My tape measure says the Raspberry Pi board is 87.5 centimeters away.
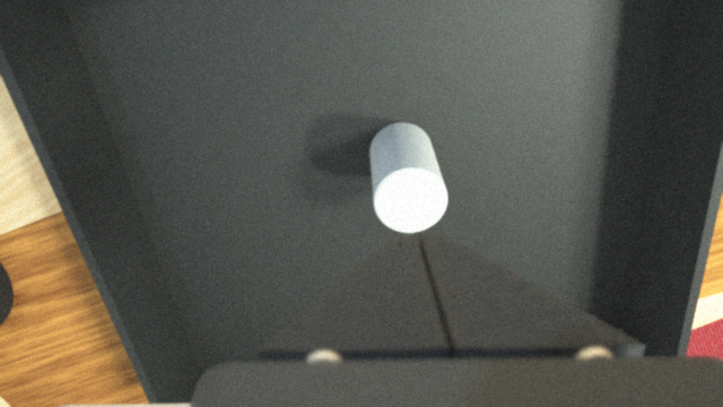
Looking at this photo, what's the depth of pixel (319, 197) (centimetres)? 30.3
